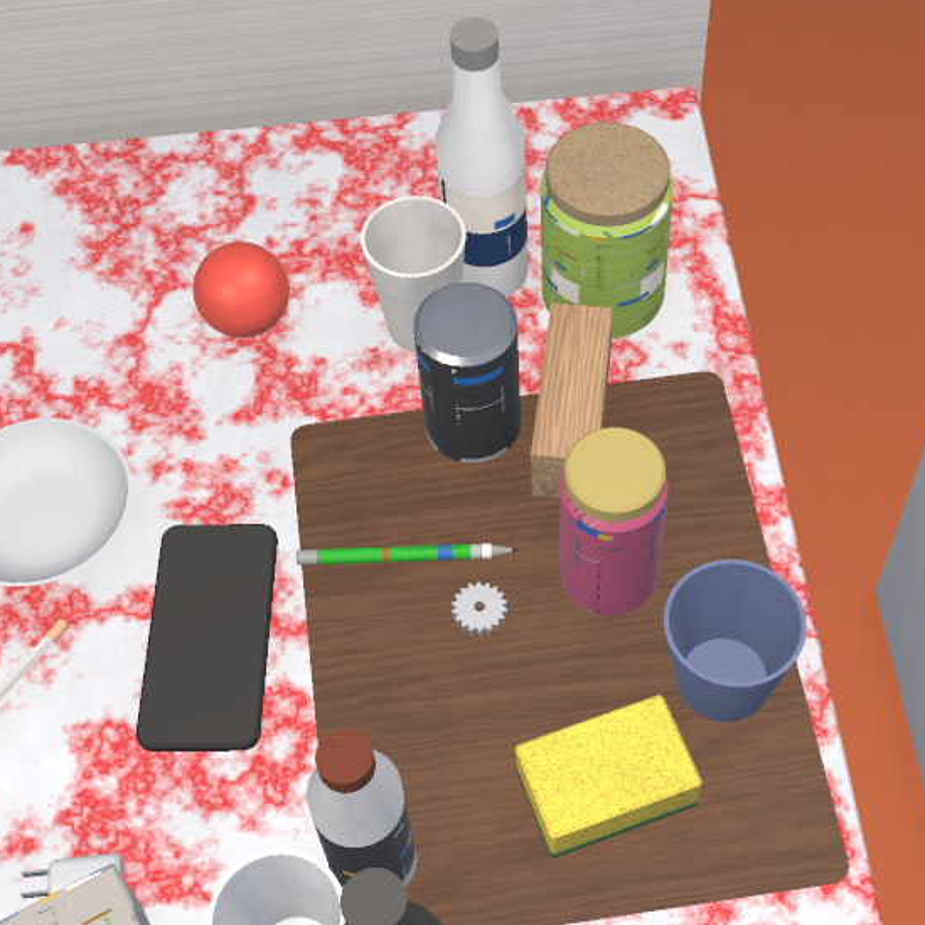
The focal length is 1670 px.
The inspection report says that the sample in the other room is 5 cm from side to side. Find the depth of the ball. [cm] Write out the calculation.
Physical span ~ 6.6 cm
Edges: (192, 290), (288, 290)
Span in pixels = 288 - 192 = 96 px
Distance from the camera = focal length * physical span / span in pixels = 1670 * 6.6 / 96 = 114.8 cm
